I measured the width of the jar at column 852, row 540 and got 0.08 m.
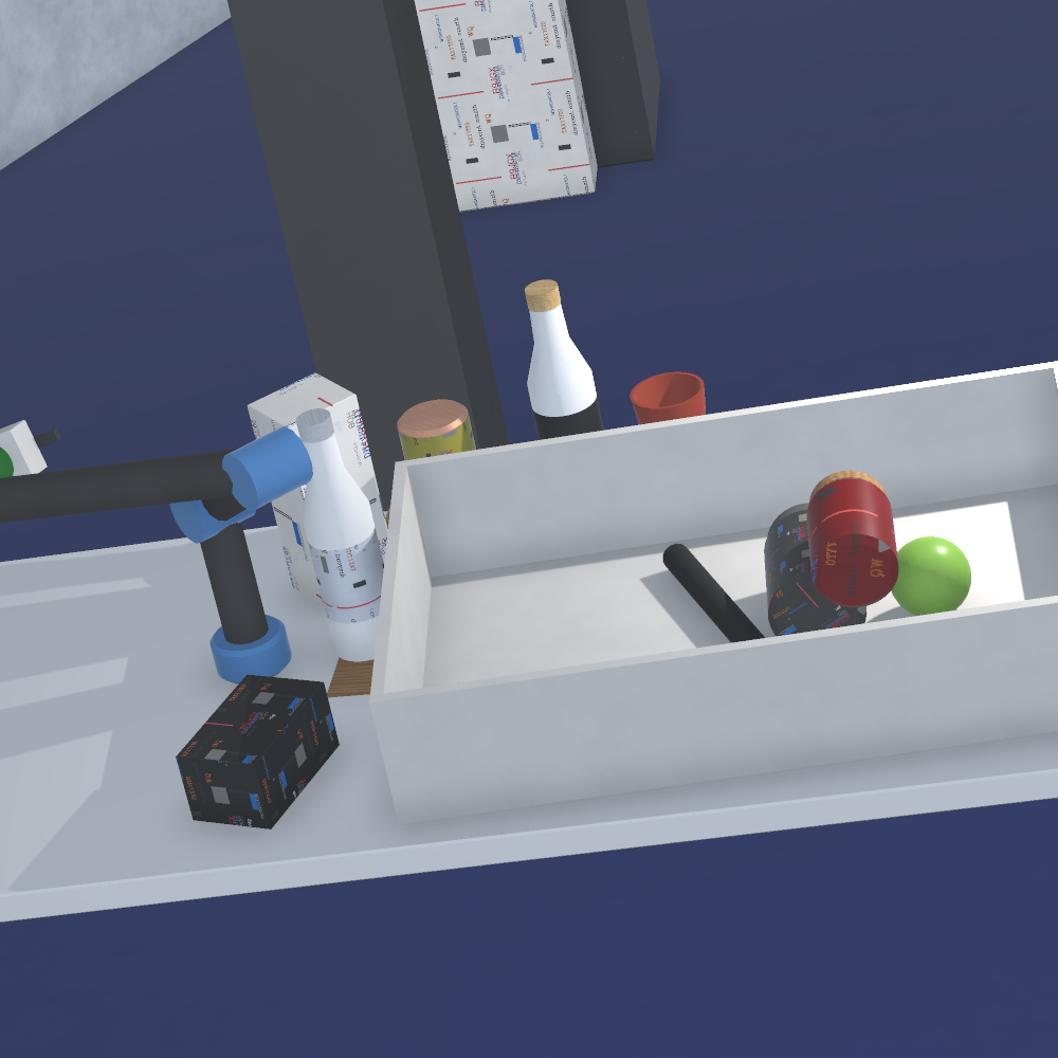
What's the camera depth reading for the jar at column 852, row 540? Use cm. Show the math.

Physical size ≈ 8.0 cm, as given
Edge pixels: (809, 544), (894, 533)
Size in the image = sqrt((894 - 809)^2 + (544 - 533)^2) = 86 px
Focal length ≈ 3780 px
Depth = focal length * physical size / size in the image = 3780 * 8.0 / 86 = 351.6 cm
